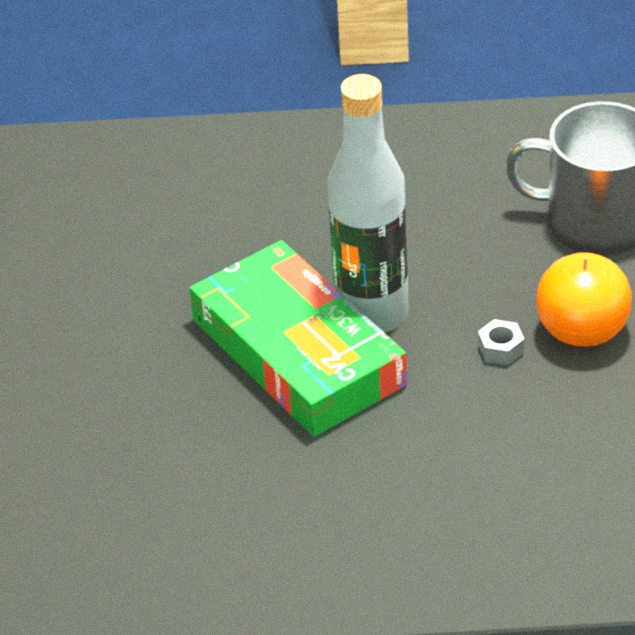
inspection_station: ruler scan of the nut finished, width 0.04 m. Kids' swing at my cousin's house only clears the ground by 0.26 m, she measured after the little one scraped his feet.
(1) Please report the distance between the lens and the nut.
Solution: Approx. 2.2 m.
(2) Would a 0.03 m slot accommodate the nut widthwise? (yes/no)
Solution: No.
